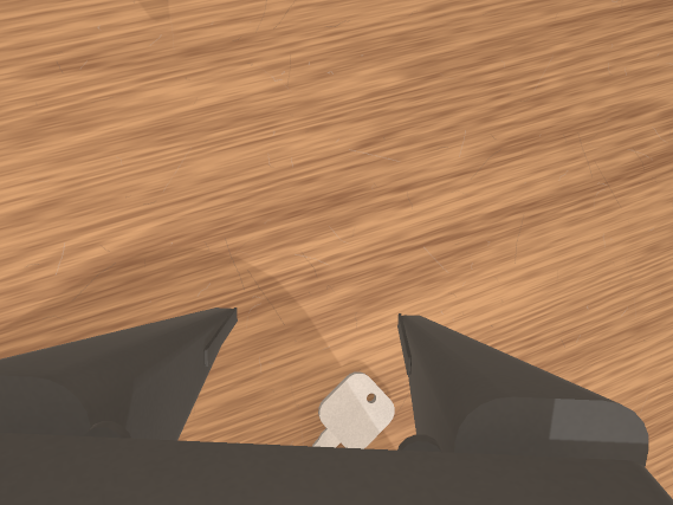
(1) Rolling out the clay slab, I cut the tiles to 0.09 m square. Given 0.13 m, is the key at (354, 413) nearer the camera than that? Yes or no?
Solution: no
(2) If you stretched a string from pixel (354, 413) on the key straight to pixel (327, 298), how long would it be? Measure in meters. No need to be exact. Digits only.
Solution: 0.05
